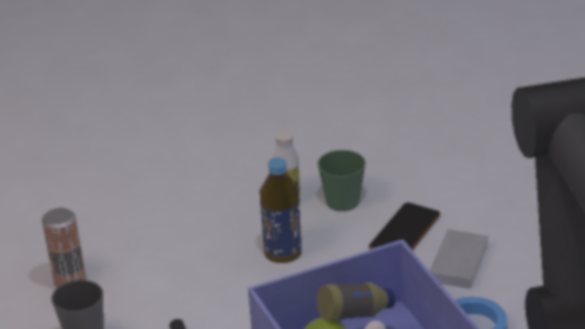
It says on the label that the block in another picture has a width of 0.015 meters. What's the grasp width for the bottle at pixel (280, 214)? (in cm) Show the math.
Distance ~ 235.8 cm
Edges: (261, 211), (299, 209)
Span in pixels = sqrt((299 - 261)**2 + (211 - 209)**2) = 38 px
Focal length ~ 1460 px
Physical span = distance * span in pixels / focal length = 235.8 * 38 / 1460 = 6.1 cm
